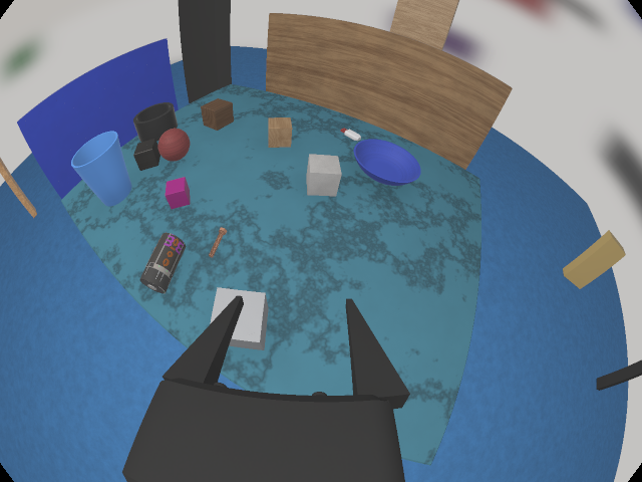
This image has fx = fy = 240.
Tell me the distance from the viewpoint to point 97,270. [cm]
103.5
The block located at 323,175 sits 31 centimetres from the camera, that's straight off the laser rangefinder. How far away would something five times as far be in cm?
155
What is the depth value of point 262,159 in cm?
37.3
